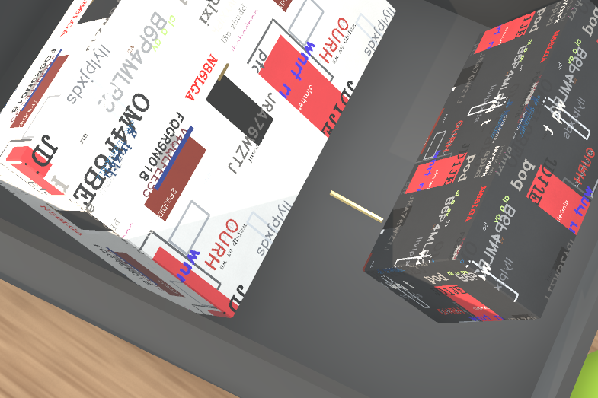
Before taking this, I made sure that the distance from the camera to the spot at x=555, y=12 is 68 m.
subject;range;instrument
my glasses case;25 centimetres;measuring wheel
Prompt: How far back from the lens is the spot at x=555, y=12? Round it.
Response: That 68 m doesn't fit this picture. I'd estimate 68 centimetres.

